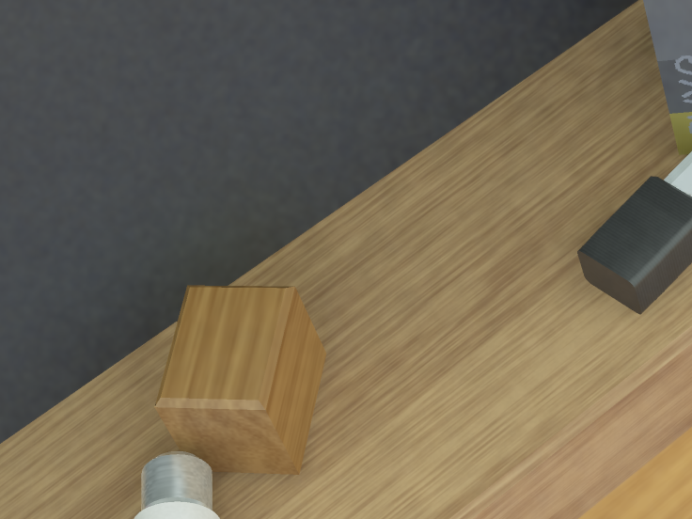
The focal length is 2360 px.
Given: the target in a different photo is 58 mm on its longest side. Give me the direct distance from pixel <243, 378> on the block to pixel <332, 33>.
73 mm
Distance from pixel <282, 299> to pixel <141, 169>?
38 mm
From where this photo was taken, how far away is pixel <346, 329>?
489 mm
